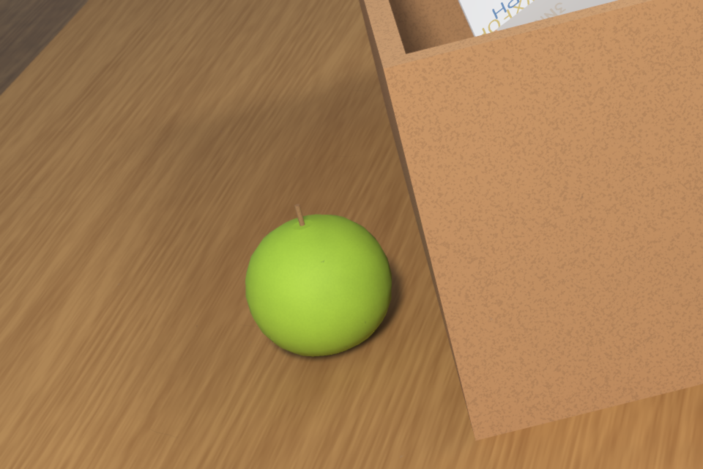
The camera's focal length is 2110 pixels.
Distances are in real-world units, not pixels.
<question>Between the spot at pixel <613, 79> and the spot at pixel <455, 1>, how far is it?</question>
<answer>It comes to 15.7 inches.</answer>
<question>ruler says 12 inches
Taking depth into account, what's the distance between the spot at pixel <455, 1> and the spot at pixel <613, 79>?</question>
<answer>It's 12 inches, as stated.</answer>
